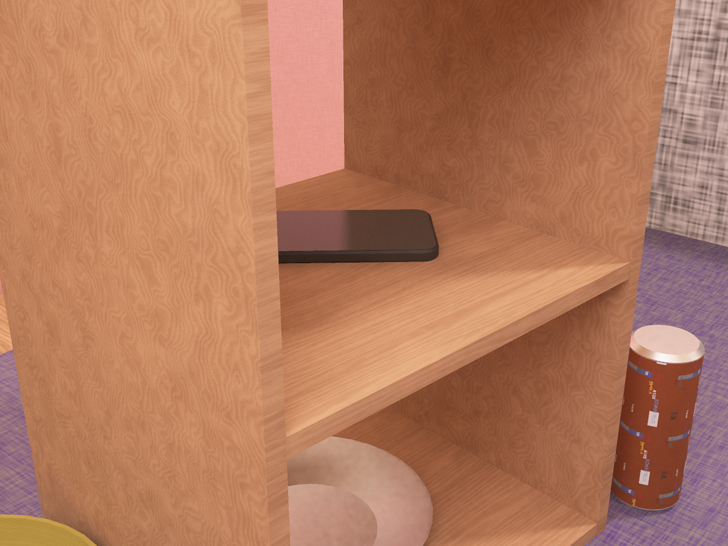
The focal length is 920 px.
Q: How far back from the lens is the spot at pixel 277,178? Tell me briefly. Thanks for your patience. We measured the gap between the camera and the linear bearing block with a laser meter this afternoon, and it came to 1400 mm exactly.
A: About 2994 mm from the camera.
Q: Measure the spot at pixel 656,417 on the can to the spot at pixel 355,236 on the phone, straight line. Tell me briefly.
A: 254 mm or so.
